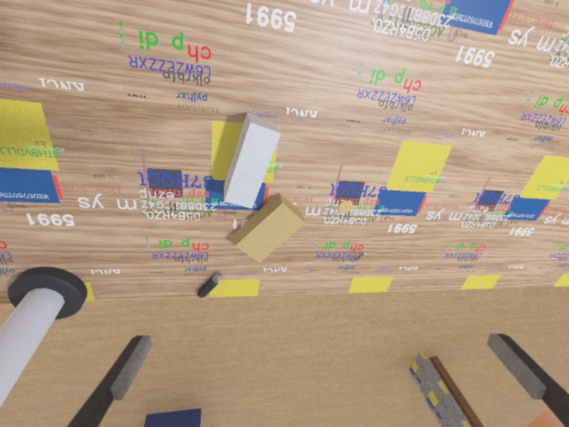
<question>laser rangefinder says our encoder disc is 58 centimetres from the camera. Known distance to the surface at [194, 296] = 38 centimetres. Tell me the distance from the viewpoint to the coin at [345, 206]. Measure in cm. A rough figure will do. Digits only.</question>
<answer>34</answer>
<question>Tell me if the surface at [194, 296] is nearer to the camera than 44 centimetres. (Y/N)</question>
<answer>Y</answer>
